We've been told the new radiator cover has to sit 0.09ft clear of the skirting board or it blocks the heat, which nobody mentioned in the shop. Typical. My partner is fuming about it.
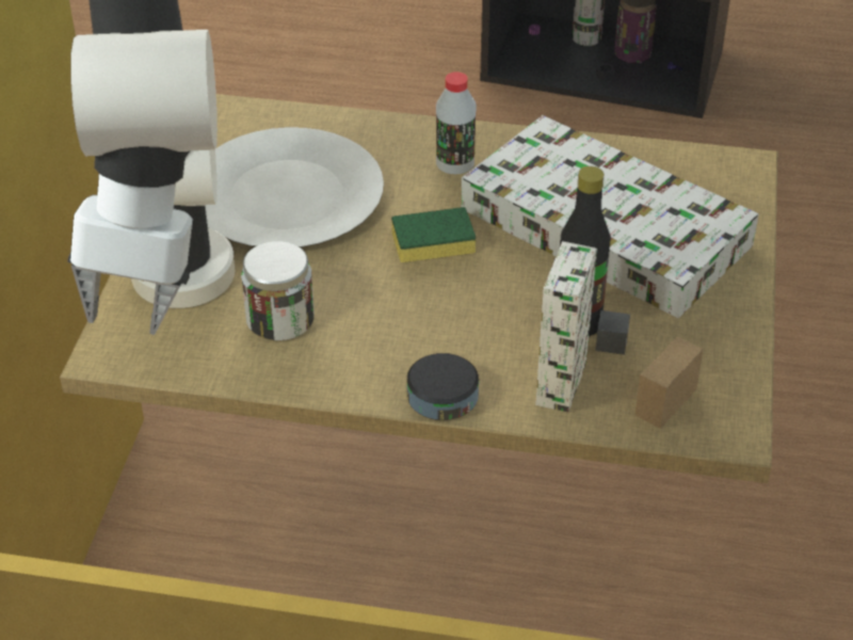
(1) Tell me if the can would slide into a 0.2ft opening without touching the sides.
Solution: no
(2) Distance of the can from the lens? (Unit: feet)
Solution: roughly 6ft
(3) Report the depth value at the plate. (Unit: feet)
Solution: roughly 7ft
